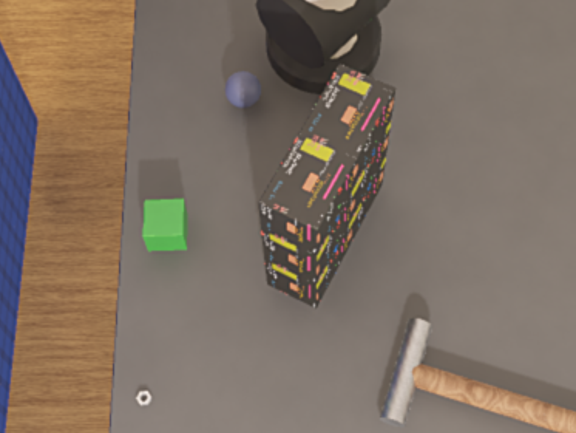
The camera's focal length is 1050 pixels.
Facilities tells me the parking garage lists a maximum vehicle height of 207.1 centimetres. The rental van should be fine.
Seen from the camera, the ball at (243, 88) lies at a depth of 122 centimetres.
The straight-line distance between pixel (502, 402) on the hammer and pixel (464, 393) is 4 centimetres.
